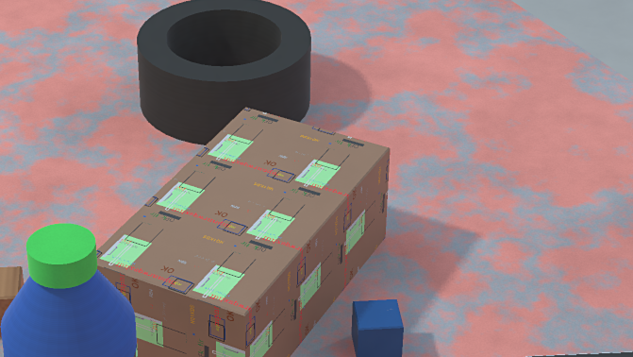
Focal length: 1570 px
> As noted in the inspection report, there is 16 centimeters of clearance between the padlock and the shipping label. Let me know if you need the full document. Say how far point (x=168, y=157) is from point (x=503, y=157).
Around 21.2 centimeters
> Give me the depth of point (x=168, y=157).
Around 98.9 centimeters
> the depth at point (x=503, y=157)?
Around 99.6 centimeters
